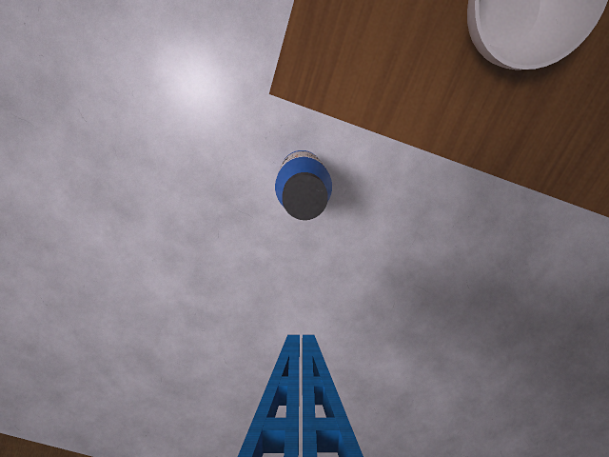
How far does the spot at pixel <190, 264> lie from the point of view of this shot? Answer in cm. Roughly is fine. 33 cm
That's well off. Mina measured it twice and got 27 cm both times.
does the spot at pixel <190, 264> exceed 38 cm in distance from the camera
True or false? false
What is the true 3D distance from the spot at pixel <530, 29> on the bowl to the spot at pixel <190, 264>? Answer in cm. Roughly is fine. 33 cm
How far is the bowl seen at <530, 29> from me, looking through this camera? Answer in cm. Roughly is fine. 21 cm
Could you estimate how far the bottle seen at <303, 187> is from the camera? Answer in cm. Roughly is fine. 15 cm
